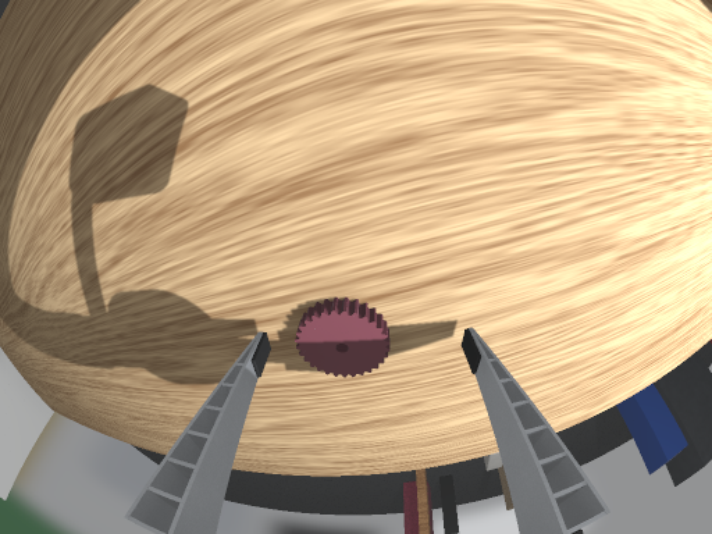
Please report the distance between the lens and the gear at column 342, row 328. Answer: Around 5.4 inches
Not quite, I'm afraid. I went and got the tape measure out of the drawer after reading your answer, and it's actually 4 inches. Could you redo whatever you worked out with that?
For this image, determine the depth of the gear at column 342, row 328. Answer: 4 inches
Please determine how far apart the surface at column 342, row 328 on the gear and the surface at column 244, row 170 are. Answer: Around 2.6 inches
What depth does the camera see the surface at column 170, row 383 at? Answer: Around 5.9 inches
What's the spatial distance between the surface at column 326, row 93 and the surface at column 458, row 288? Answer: Around 3.2 inches
